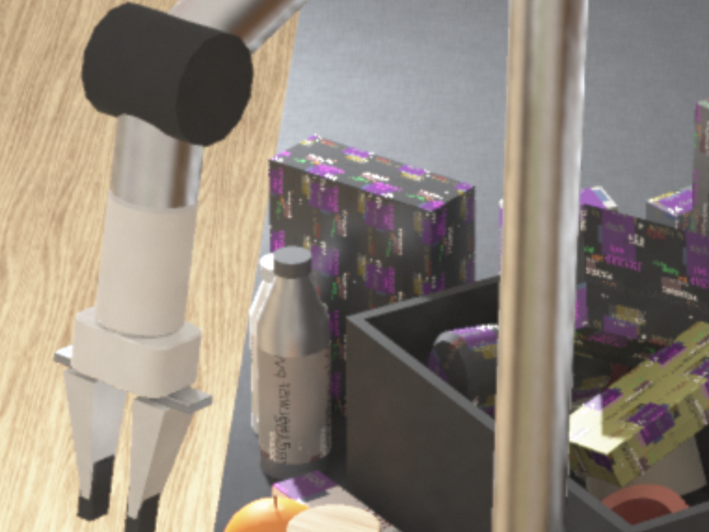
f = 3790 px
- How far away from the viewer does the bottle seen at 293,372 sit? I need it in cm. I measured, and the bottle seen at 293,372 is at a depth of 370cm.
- 370cm.
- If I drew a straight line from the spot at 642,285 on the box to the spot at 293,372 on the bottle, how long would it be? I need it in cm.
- 38cm.
